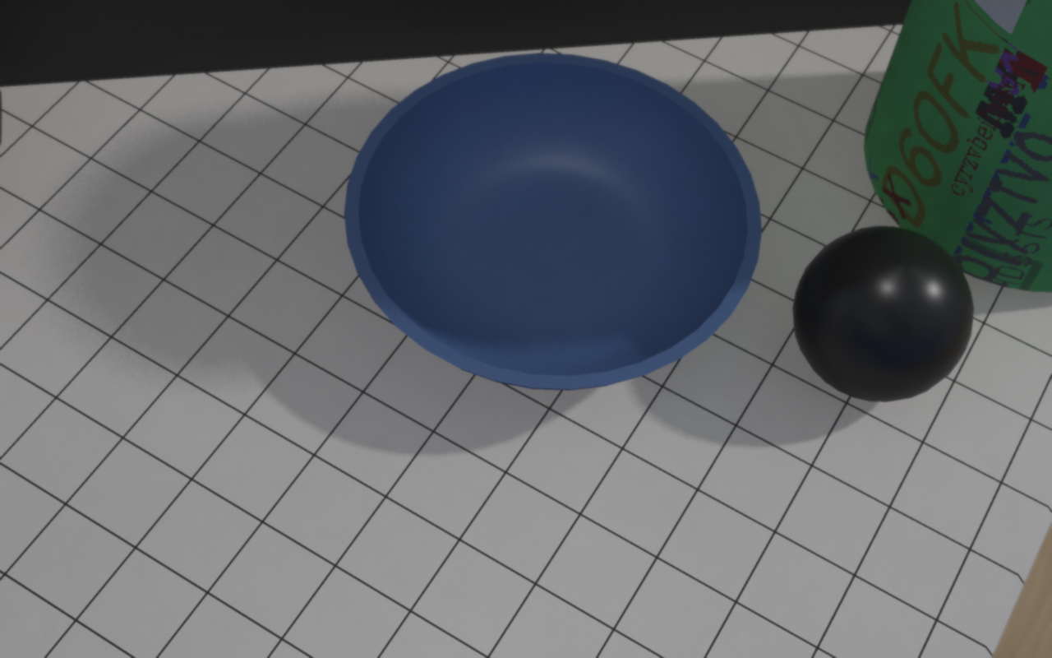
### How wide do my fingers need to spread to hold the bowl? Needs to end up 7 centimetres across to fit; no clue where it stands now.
8.8 centimetres.

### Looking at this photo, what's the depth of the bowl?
32.5 centimetres.

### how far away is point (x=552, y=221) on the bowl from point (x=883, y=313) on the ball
8 centimetres.

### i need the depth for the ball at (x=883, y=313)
28.1 centimetres.

